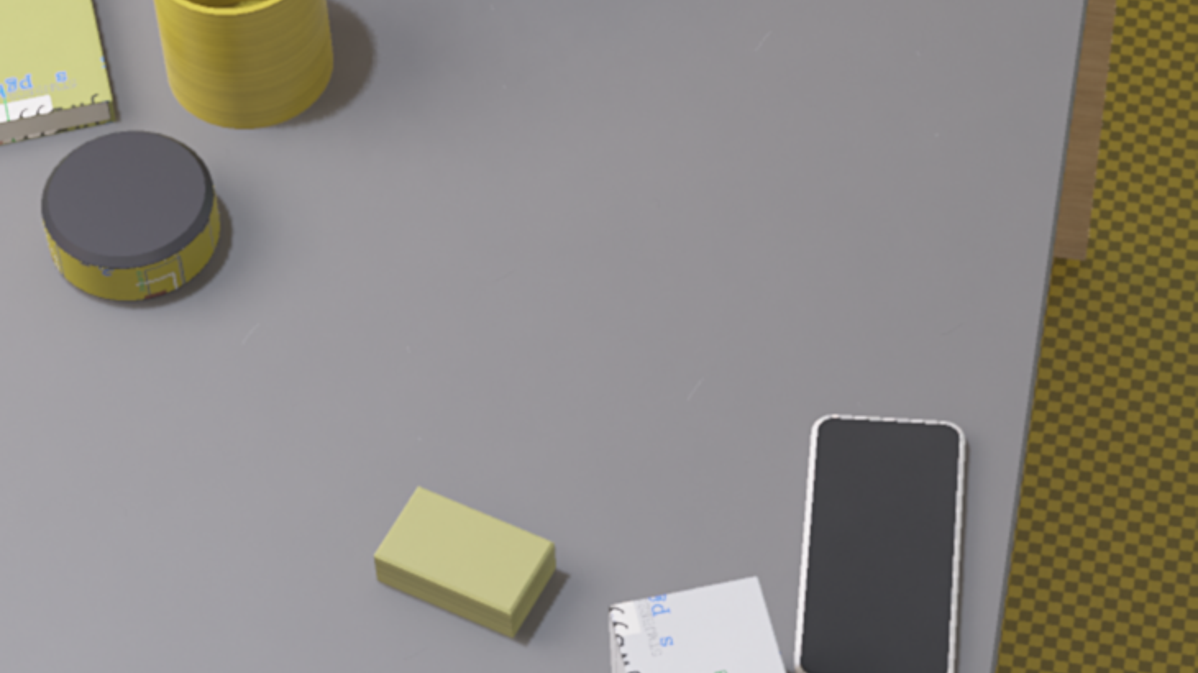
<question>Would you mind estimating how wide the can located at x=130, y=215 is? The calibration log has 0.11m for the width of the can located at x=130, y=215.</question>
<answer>0.11m</answer>
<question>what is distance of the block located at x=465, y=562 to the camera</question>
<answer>2.42m</answer>
